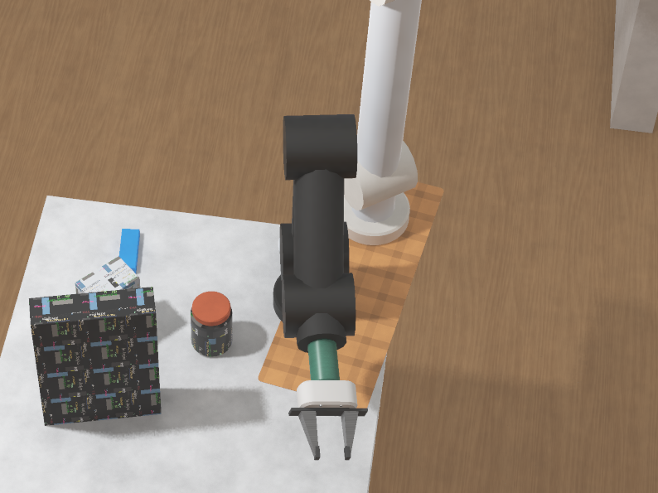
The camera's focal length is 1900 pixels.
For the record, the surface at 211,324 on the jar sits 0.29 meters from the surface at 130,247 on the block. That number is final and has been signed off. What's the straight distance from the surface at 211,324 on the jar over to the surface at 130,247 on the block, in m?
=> No need to estimate: it's 0.29 meters.
